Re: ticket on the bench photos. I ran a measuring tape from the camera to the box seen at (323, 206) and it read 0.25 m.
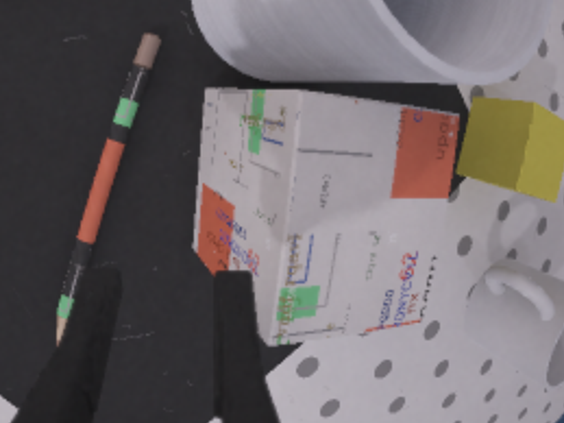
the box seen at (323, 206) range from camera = 0.25 m
